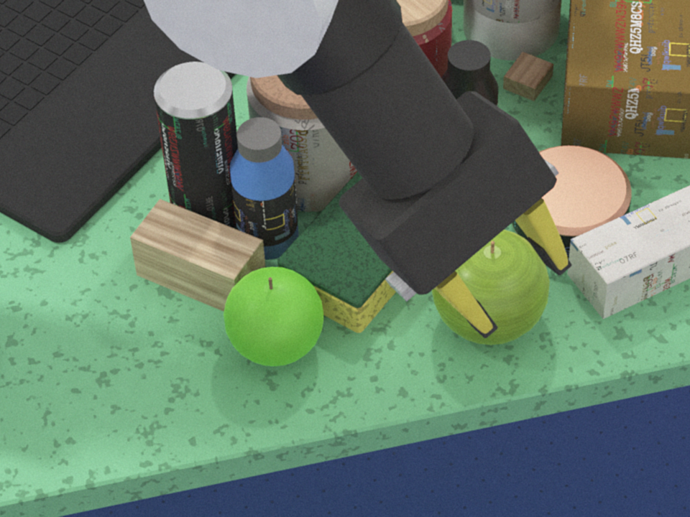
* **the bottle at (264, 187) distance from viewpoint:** 132 centimeters
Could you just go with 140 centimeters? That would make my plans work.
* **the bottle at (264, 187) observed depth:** 132 centimeters
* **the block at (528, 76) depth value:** 147 centimeters
